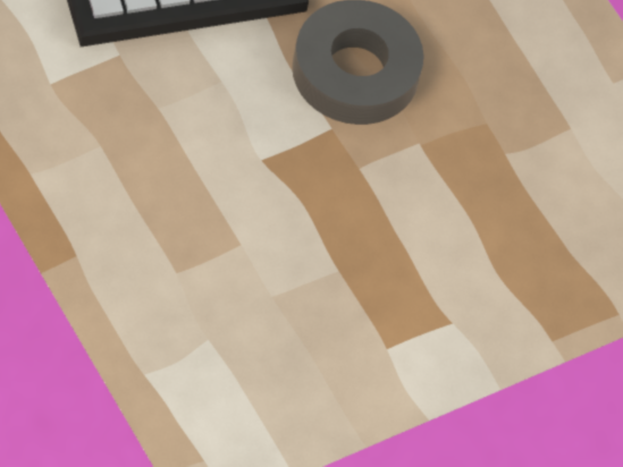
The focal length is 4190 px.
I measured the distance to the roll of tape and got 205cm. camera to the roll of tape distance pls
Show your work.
Distance = 205.0 cm (as stated)
There's nothing to calculate: the depth is 205.0 cm.
